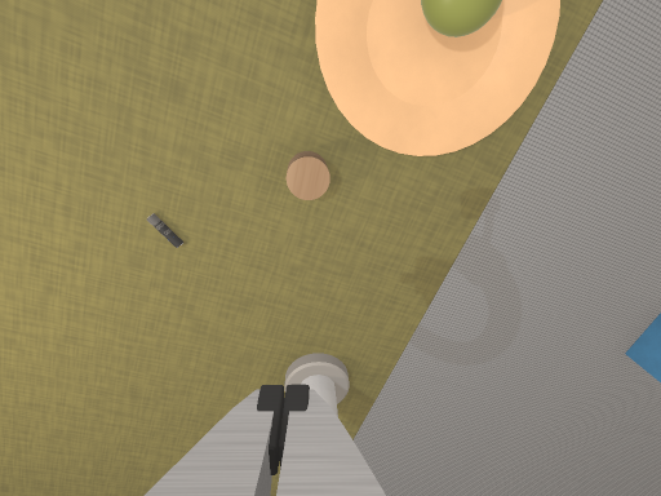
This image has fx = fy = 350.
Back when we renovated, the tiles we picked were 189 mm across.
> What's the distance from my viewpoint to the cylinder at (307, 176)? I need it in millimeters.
344 mm
